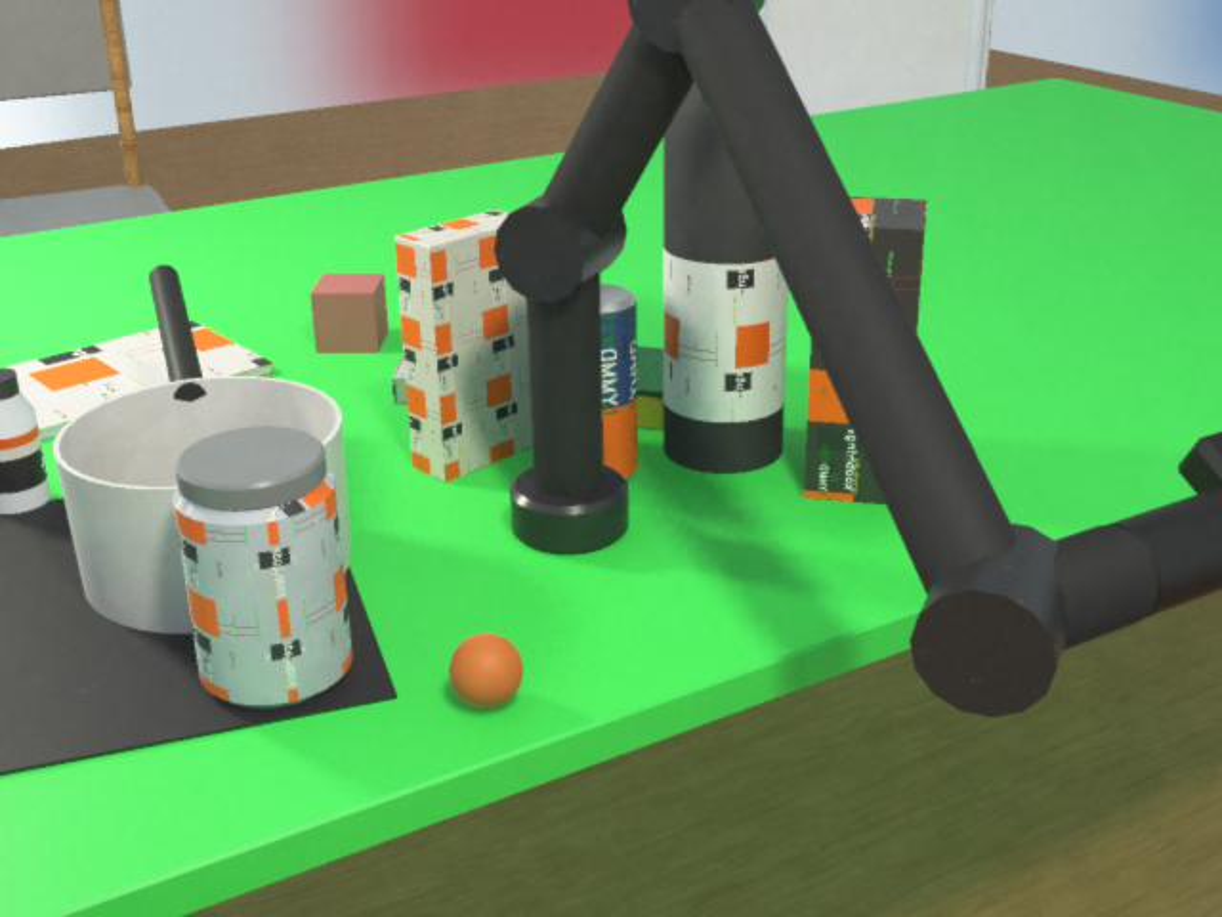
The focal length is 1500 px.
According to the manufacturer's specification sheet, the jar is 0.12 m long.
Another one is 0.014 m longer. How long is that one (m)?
0.134 m
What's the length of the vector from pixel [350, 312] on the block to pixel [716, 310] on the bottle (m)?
around 0.321 m
